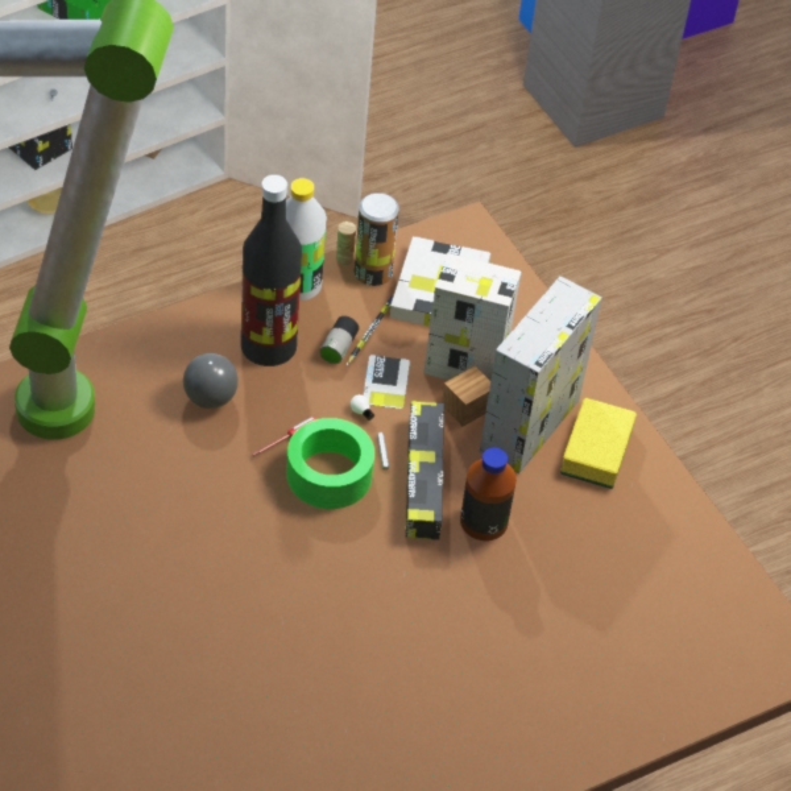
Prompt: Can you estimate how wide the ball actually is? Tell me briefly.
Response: The true width of the ball is 0.07 m.

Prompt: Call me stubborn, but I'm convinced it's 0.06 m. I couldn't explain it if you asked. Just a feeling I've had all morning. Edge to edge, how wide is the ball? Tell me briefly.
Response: Measured across, the ball comes to 0.07 m.

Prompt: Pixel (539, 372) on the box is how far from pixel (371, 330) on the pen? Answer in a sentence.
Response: The segment joining pixel (371, 330) on the pen and pixel (539, 372) on the box has a length of 0.35 m.

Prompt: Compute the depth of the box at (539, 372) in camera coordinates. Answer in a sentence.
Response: The camera is separated from the box at (539, 372) by 2.49 m.

